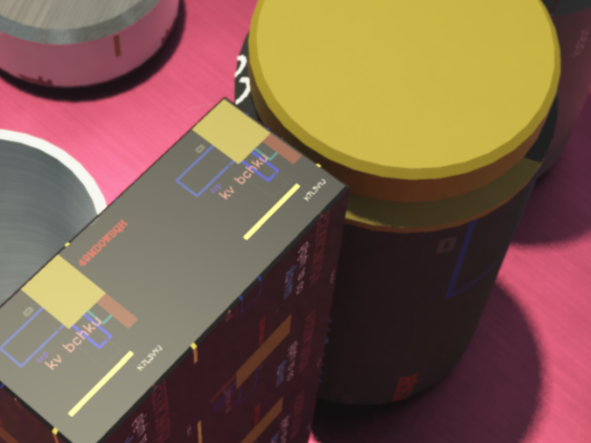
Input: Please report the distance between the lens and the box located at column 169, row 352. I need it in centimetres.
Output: 25.9cm.
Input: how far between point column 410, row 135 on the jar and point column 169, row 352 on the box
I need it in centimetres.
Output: 9.7cm.
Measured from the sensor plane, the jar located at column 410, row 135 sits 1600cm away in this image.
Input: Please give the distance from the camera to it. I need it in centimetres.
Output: Roughly 32.4cm. The 1600cm figure must have the wrong number or unit.
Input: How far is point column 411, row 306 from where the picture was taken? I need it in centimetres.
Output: 37.6cm.
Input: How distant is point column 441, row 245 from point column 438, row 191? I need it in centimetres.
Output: 2.4cm.
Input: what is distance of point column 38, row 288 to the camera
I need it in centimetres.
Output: 26.5cm.
